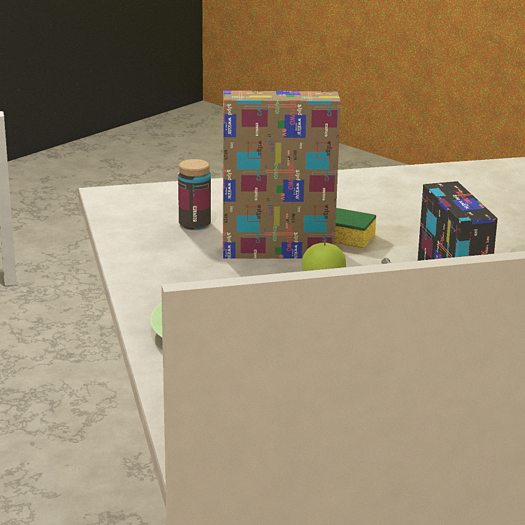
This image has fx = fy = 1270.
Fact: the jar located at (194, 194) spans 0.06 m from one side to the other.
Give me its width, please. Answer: 0.06 m
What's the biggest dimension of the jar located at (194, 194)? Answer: 0.13 m
